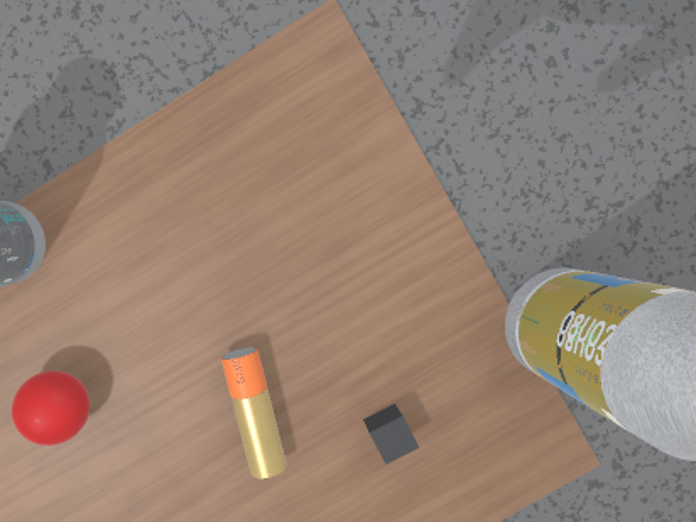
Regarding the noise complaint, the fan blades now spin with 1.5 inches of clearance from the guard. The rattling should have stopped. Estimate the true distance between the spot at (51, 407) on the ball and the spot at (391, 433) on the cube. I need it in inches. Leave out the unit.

7.1

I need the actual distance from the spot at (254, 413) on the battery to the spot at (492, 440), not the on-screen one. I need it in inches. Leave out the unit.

5.6

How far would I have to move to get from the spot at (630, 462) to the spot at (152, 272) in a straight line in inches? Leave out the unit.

11.8

